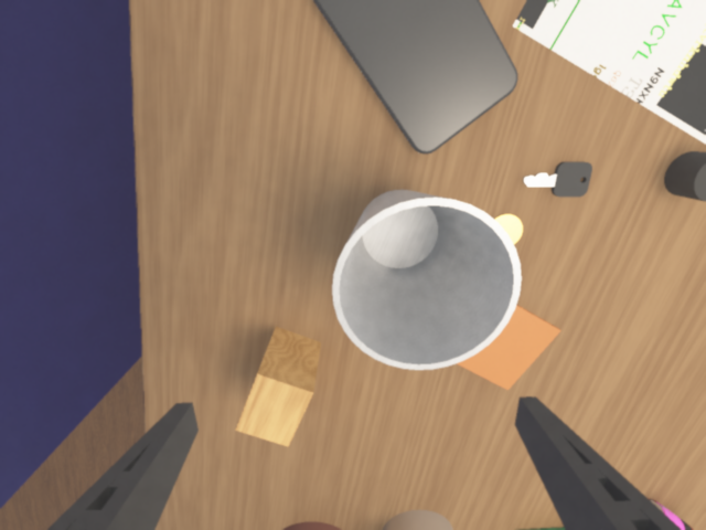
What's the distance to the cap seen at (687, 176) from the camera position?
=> 225mm
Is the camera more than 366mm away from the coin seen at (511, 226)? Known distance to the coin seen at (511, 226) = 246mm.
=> no
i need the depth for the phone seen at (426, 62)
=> 206mm
